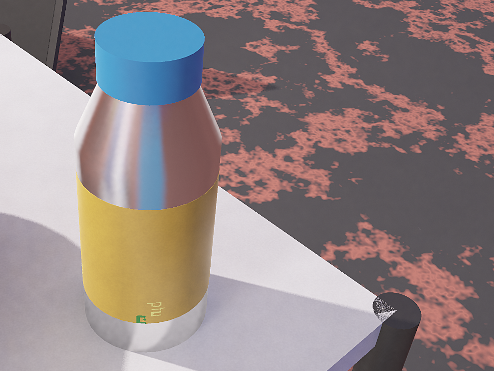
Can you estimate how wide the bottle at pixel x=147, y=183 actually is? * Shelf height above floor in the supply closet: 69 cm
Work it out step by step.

Distance ≈ 21.1 cm
Edge pixels: (76, 182), (218, 182)
Apparent size = 218 − 76 = 142 px
Focal length ≈ 700 px
Actual size = distance × apparent size ÷ focal length = 21.1 × 142 ÷ 700 = 4.3 cm
